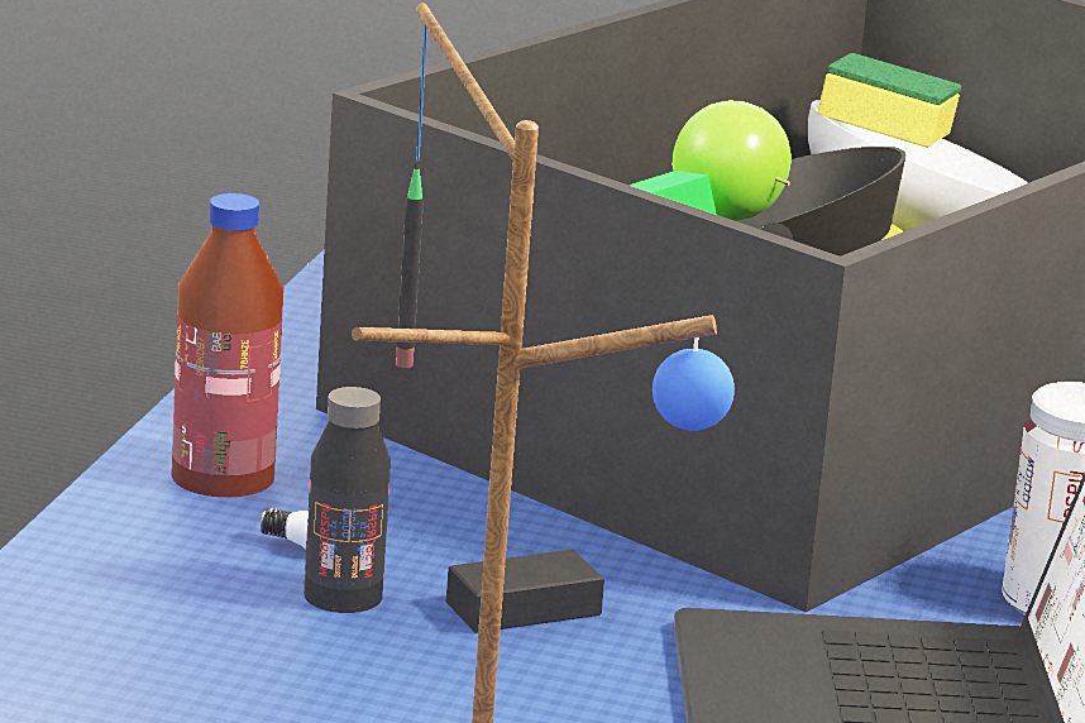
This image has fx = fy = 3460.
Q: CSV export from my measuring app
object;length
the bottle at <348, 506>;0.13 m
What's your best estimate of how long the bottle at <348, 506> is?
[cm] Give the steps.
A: Actual span = 13.0 cm (from the question)
No estimate is needed, so the answer is 13.0 cm.
